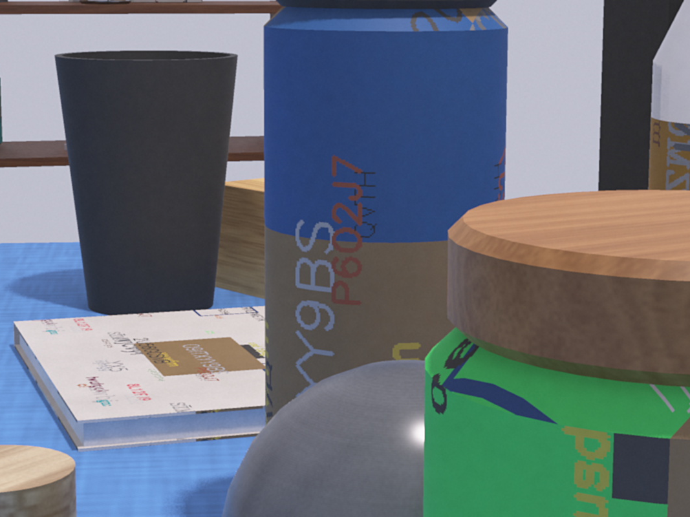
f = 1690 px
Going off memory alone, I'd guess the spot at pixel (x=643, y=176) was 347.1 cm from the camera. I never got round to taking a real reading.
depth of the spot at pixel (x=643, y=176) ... 380.8 cm.
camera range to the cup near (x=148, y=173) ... 69.4 cm.
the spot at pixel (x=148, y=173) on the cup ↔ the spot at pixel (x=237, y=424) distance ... 18.9 cm.
